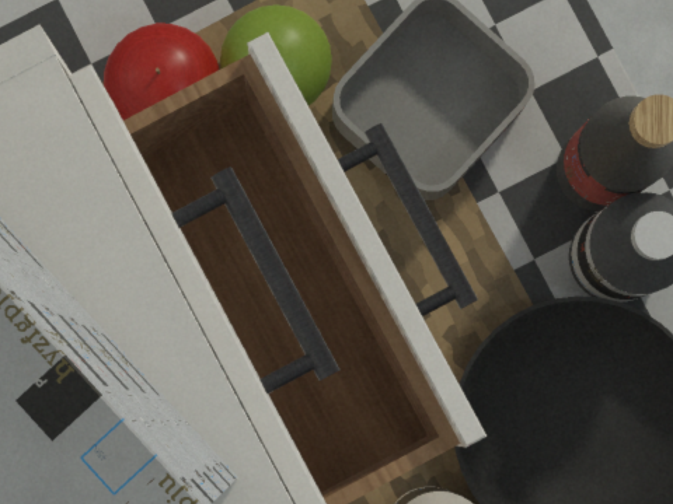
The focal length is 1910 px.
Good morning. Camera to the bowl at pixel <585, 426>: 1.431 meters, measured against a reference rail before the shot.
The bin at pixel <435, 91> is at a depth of 1.452 meters.
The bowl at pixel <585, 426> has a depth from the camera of 1.431 meters.
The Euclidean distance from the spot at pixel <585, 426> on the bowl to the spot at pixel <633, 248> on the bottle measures 0.189 meters.
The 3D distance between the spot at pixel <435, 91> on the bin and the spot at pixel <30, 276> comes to 0.774 meters.
